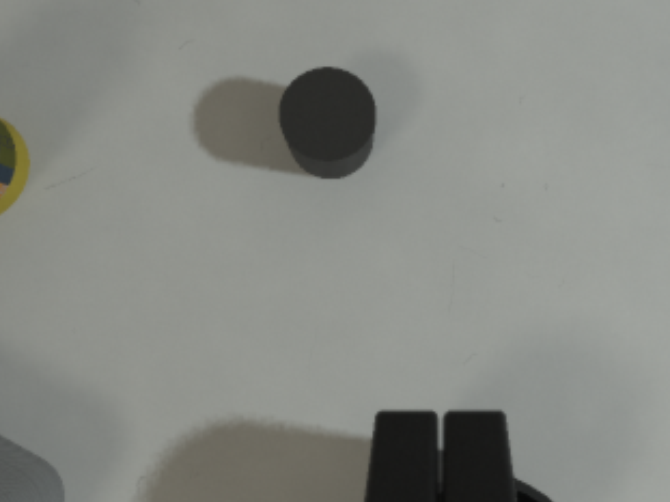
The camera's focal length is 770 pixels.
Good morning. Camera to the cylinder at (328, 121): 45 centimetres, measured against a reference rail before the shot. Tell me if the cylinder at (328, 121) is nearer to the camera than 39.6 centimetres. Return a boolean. false
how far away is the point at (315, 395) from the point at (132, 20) about 27.6 centimetres
